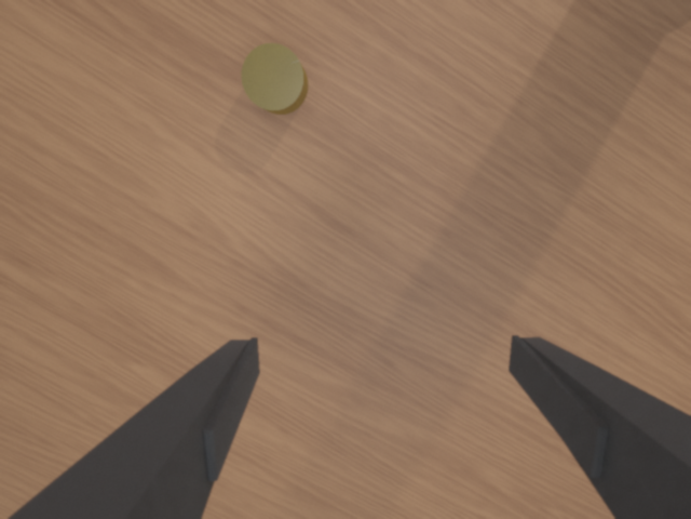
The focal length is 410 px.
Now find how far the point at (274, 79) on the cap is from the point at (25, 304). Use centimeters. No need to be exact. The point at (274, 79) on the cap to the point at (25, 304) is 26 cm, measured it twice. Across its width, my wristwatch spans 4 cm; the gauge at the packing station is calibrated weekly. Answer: 26 cm
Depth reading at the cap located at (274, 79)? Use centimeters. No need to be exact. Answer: ~25 cm
